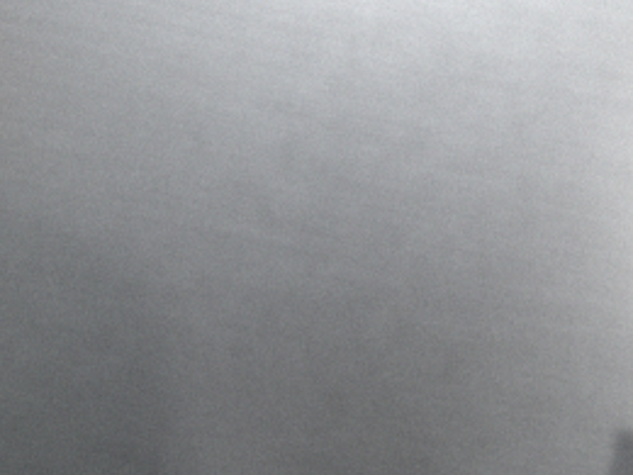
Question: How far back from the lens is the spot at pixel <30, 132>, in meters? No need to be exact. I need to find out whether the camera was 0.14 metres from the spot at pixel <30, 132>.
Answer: 0.11 metres.

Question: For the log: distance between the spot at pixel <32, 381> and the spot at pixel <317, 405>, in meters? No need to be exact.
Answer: 0.03 metres.

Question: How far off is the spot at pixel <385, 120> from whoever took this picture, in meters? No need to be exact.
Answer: 0.1 metres.

